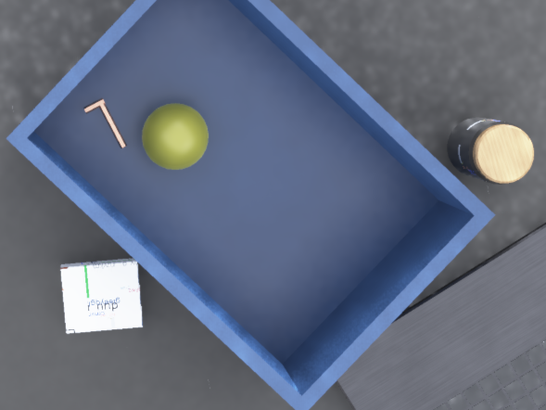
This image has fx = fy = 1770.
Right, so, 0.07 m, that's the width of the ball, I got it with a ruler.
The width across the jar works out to 0.06 m.
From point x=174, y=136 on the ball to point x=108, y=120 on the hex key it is 0.1 m.
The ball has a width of 0.07 m.
